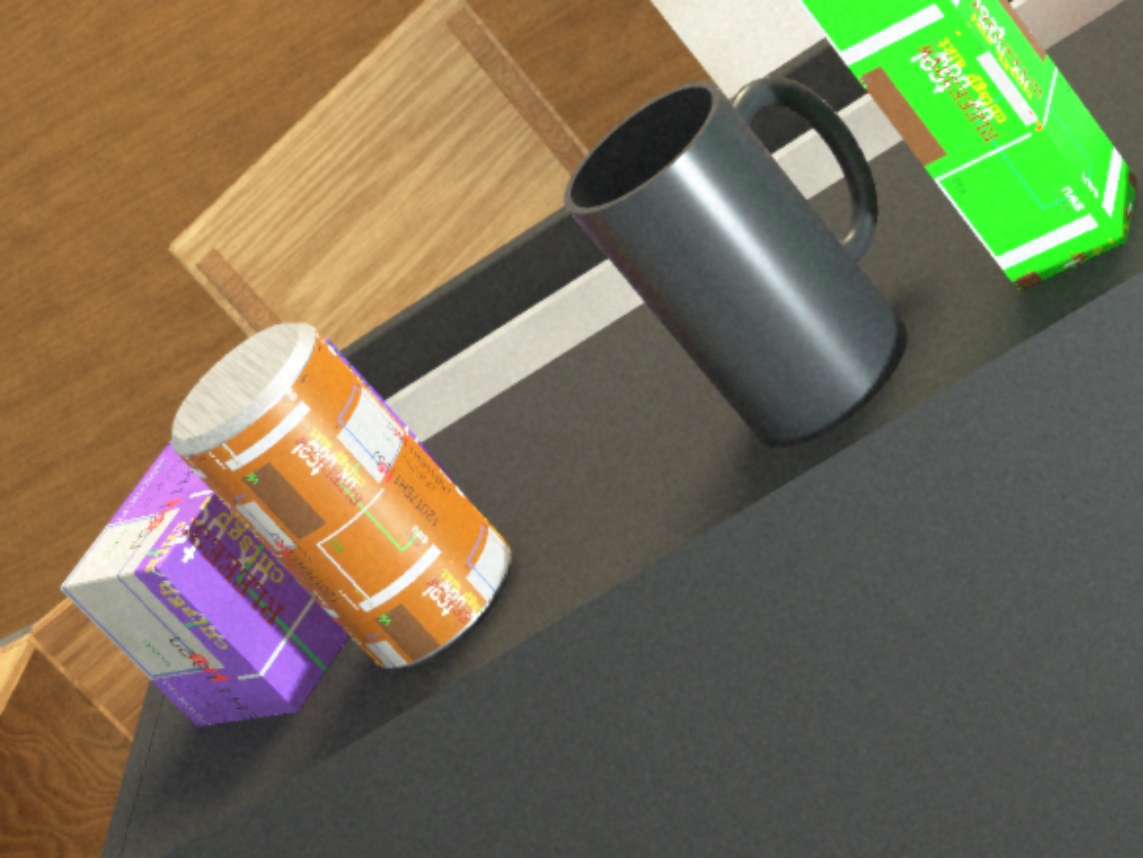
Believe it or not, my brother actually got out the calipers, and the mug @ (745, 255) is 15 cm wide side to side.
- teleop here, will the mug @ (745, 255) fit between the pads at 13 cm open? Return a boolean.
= False
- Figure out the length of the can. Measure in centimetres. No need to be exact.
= 16
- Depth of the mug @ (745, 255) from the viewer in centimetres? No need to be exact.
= 125
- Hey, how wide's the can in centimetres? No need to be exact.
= 8
